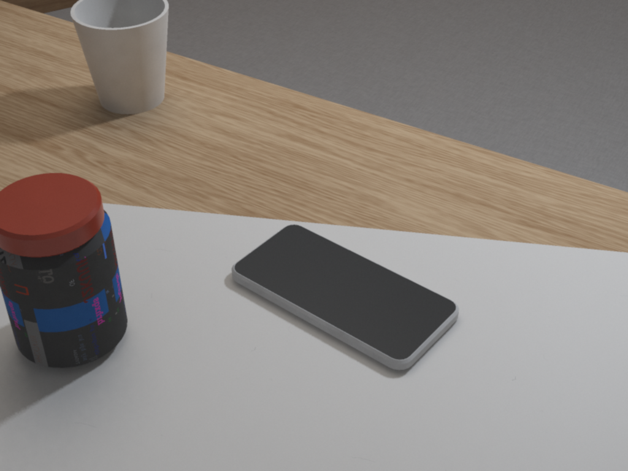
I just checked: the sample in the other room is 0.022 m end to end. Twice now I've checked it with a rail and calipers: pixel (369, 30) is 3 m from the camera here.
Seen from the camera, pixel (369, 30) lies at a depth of 3 m.
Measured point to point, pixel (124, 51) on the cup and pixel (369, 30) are 2.275 m apart.
